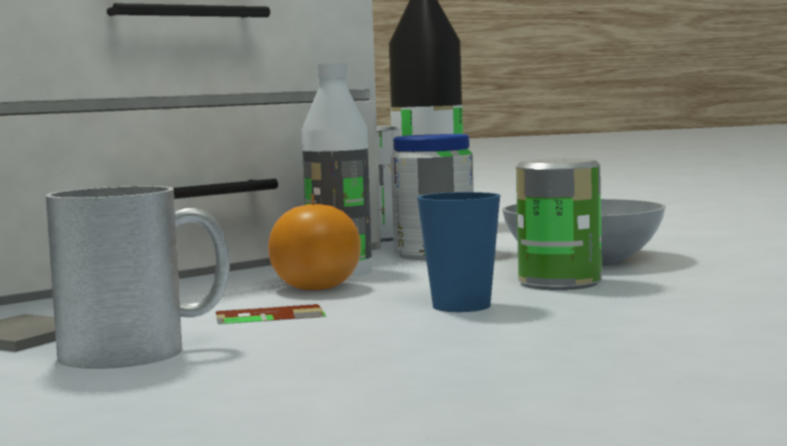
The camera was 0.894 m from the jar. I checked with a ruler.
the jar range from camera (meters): 0.894
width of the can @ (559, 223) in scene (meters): 0.056
